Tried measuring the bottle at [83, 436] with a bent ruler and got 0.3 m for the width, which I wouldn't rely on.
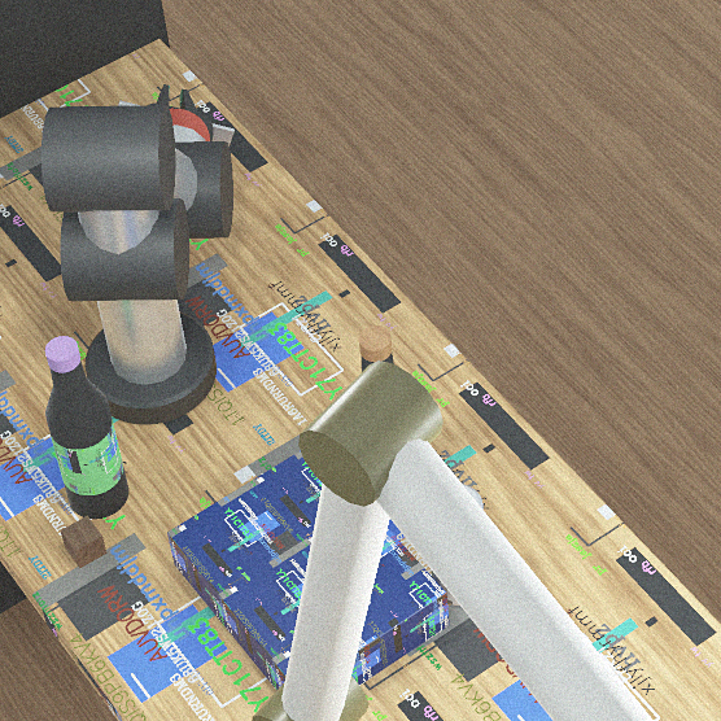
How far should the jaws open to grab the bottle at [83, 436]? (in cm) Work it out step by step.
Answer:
Distance ≈ 232.0 cm
Edge pixels: (50, 435), (112, 419)
Size in the image = sqrt((112 - 50)^2 + (435 - 419)^2) = 64 px
Focal length ≈ 2440 px
Actual size = distance * size in the image / focal length = 232.0 * 64 / 2440 = 6.1 cm
